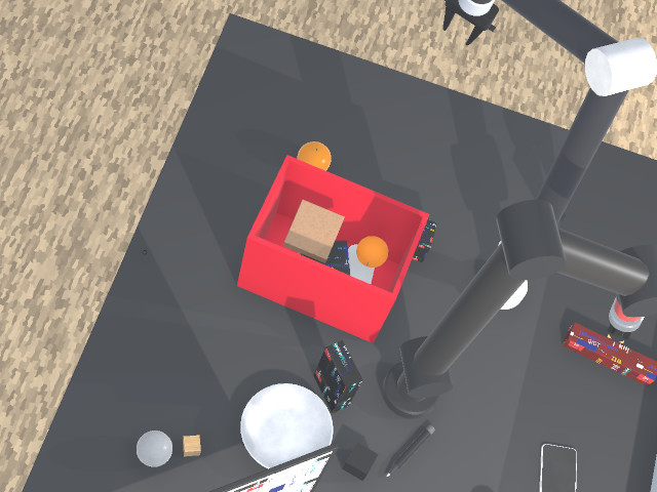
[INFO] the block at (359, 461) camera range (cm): 223
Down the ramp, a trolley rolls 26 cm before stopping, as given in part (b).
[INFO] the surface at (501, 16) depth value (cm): 372
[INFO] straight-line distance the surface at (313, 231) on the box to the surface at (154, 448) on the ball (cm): 51
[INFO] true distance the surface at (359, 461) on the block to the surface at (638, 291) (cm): 64
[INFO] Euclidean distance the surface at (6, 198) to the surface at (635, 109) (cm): 190
